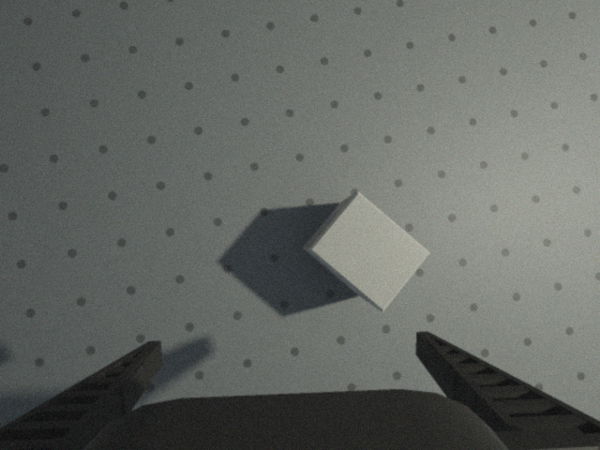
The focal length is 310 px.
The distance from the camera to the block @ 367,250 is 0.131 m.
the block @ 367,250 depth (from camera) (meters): 0.131
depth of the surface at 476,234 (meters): 0.176
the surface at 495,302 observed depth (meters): 0.174
